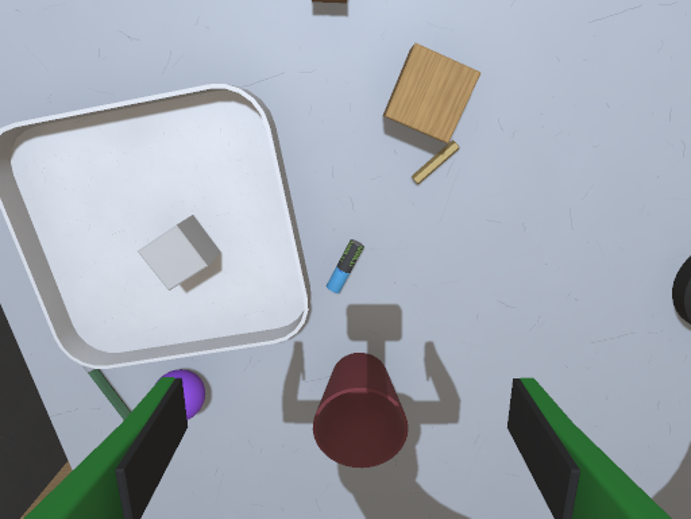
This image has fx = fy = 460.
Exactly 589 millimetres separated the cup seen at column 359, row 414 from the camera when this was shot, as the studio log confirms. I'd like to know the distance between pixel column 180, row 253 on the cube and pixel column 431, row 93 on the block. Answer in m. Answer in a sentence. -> I get 0.309 m.
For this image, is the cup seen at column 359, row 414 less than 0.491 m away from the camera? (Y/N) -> N
